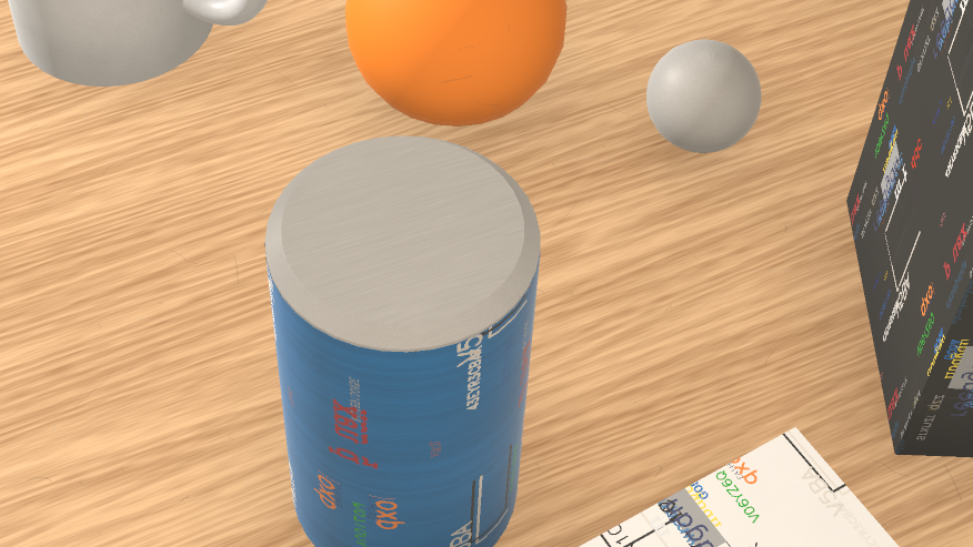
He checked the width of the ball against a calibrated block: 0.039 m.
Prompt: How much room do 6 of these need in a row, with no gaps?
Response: 0.234 m

